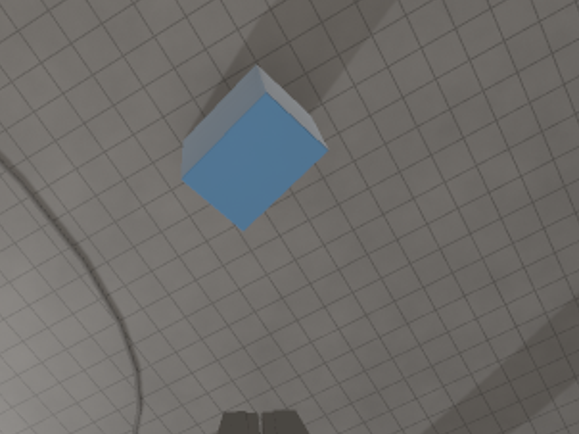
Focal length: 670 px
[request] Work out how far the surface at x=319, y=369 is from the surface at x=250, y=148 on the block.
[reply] 9.2 in
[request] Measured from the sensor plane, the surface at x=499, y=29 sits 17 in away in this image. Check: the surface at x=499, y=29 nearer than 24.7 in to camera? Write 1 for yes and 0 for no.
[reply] 1
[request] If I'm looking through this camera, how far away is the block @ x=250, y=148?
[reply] 14.7 in
